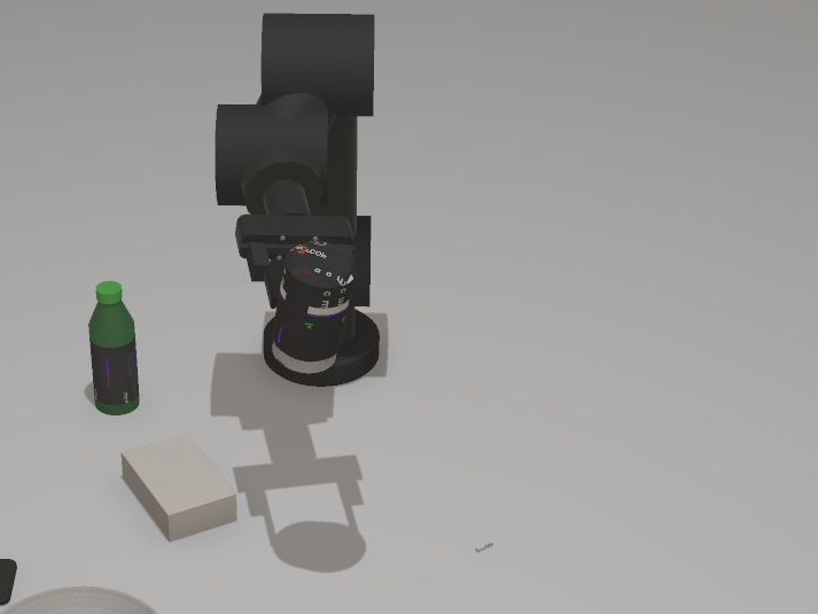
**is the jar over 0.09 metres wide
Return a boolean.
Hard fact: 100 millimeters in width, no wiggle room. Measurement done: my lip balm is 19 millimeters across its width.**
True

